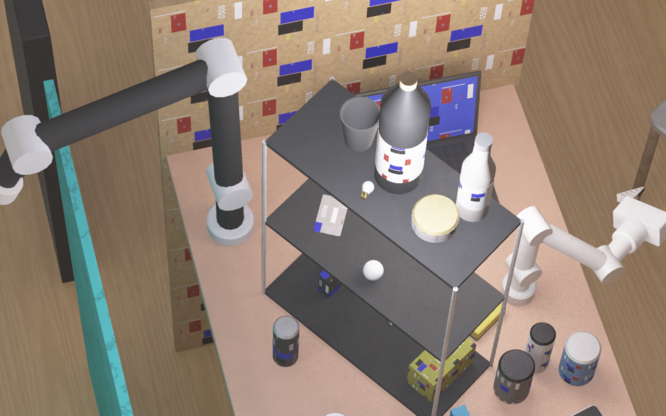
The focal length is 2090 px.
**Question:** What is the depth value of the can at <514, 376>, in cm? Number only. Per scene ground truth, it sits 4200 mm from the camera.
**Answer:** 420

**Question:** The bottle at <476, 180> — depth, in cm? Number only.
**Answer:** 370

